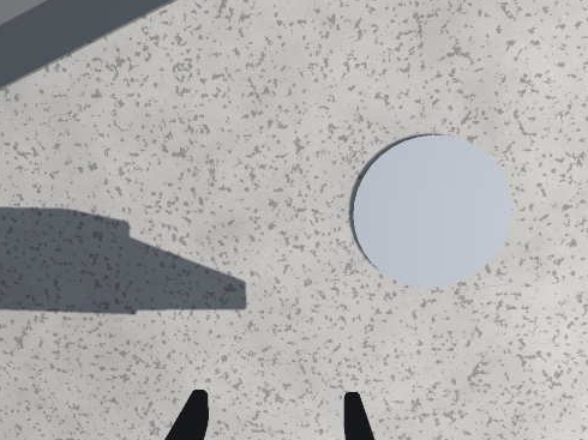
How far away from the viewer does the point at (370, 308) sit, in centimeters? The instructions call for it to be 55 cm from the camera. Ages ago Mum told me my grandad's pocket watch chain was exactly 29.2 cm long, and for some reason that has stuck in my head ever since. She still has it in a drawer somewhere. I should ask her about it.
28 cm.
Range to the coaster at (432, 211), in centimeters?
26.2 cm.
